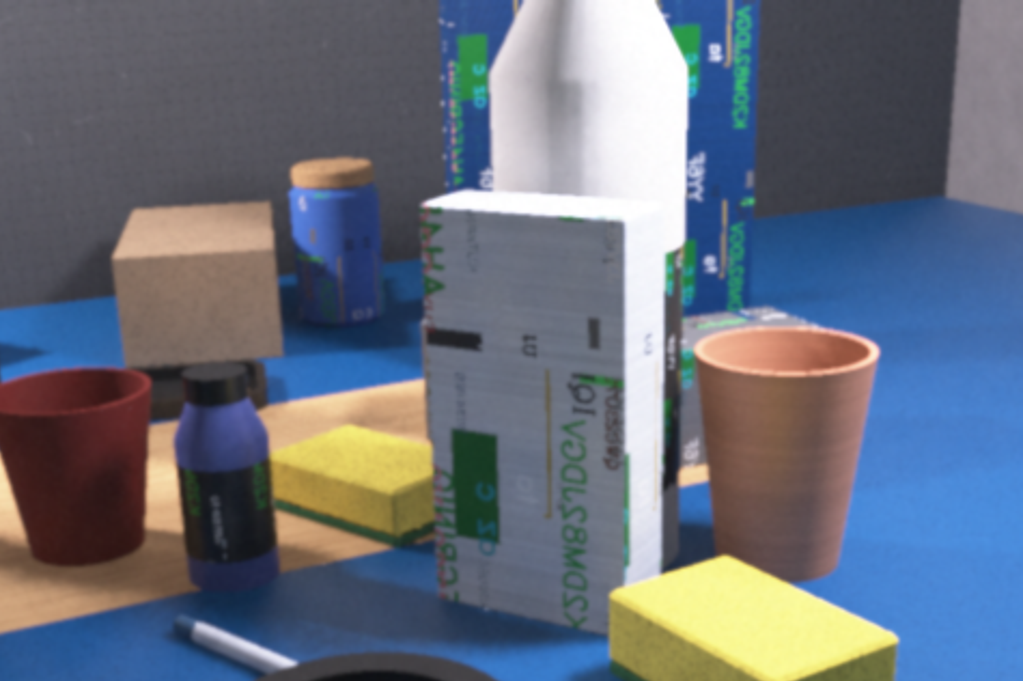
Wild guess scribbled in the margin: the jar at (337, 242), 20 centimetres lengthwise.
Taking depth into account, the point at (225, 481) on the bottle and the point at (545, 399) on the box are 16 centimetres apart.
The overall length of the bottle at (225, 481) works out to 11 centimetres.
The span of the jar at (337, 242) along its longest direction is 13 centimetres.
